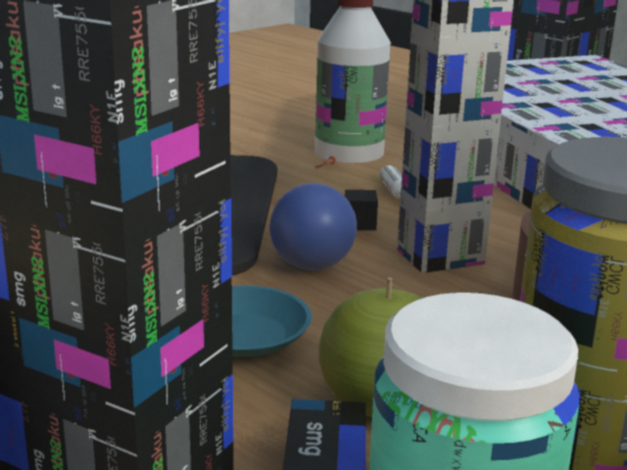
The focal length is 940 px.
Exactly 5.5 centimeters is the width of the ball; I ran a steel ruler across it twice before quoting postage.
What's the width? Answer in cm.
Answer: Using the given value, 5.5 centimeters.
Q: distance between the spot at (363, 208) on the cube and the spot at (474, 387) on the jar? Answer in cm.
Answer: It comes to 38.5 centimeters.
